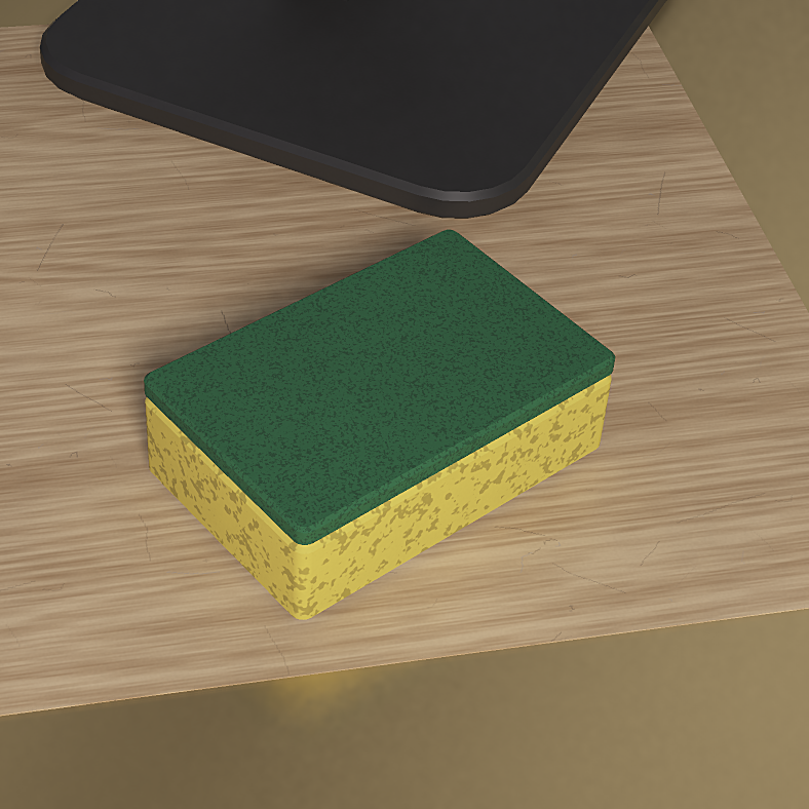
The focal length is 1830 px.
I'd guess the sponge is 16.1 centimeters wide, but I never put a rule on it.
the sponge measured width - 7.1 centimeters
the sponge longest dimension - 10.6 centimeters
